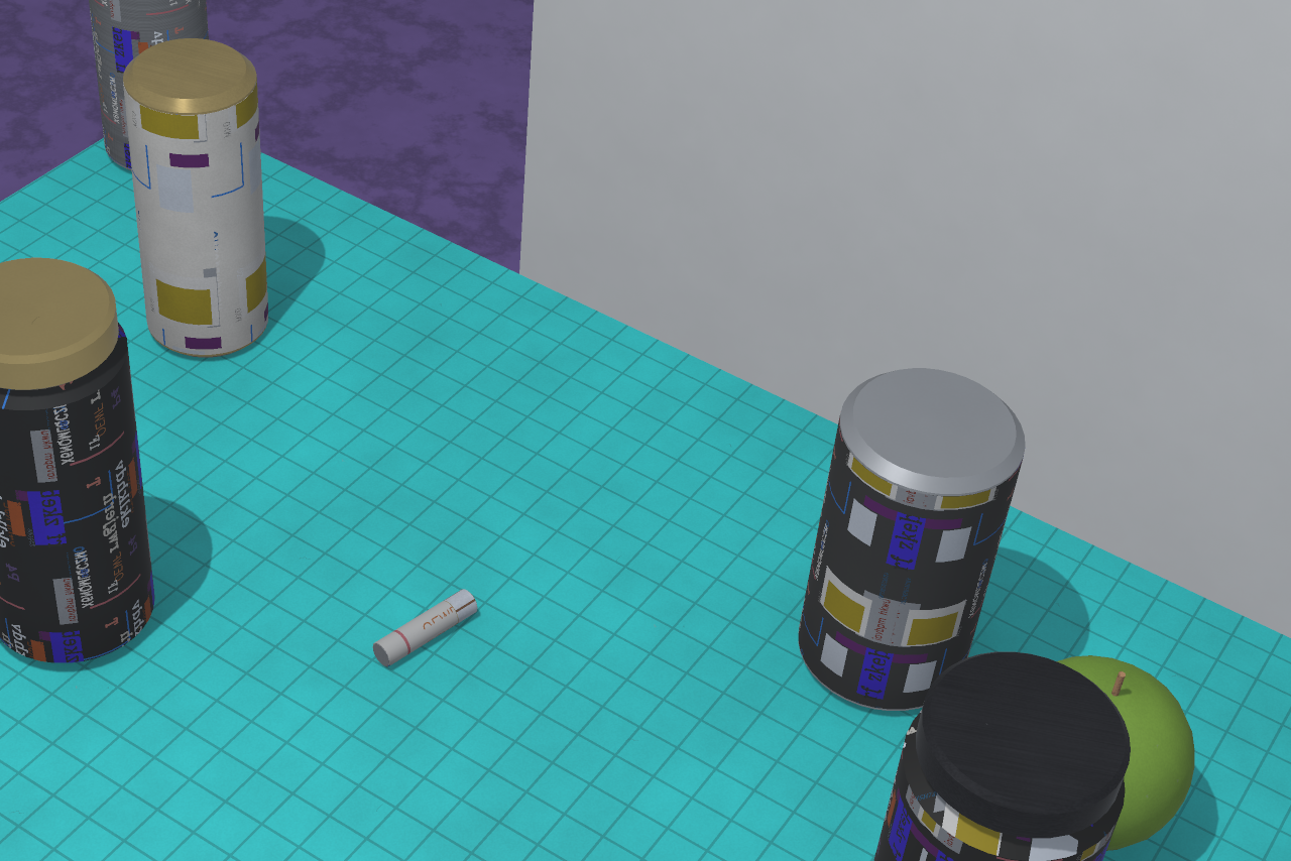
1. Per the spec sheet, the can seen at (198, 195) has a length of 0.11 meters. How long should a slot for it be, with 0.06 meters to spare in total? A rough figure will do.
That would be 0.17 meters.
